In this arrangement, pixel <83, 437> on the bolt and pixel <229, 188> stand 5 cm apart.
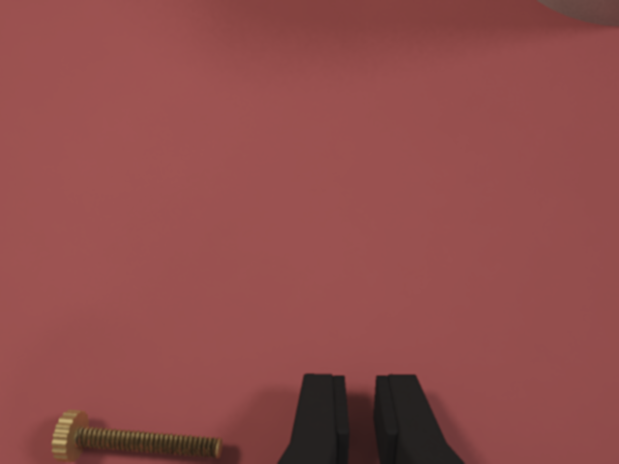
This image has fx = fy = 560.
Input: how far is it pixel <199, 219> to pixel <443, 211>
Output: Straight line: 5 cm.
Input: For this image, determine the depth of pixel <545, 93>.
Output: 12 cm.
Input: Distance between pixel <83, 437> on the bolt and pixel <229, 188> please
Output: Straight line: 5 cm.
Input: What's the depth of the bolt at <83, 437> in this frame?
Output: It's 8 cm away.
